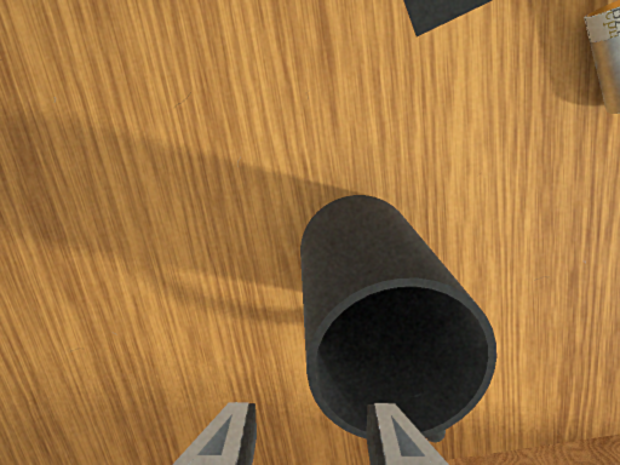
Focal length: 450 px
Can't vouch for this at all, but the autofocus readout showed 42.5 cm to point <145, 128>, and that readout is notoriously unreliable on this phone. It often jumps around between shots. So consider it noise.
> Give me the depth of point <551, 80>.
Approx. 23.8 cm
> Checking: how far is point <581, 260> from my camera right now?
Approx. 27.2 cm
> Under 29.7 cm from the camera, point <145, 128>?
Yep
